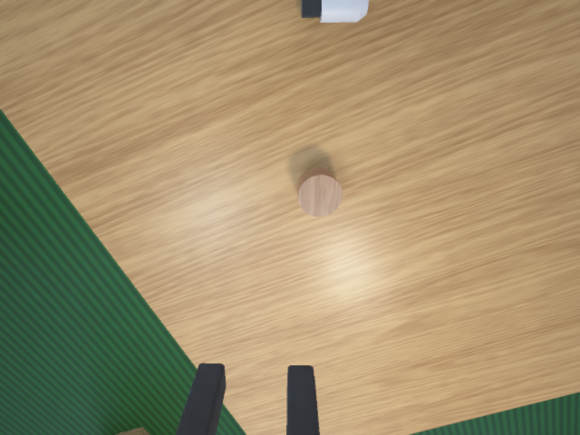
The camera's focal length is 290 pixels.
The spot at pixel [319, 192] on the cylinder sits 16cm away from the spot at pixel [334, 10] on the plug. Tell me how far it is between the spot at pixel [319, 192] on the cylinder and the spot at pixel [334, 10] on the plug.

16cm

